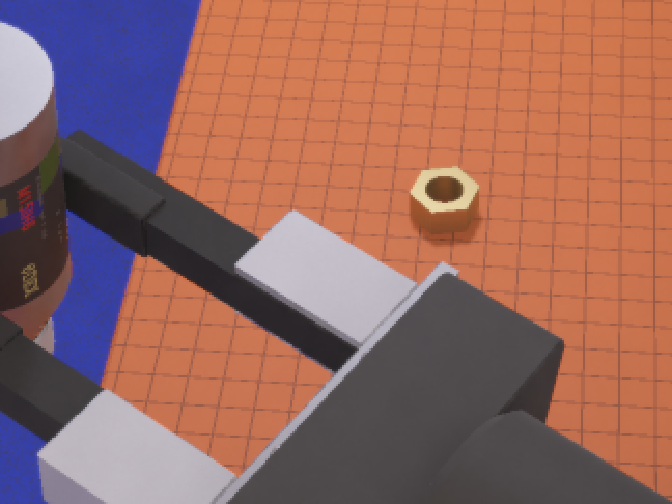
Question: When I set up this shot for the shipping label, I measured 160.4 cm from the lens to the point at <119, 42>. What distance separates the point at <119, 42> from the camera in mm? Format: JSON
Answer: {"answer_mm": 1604}

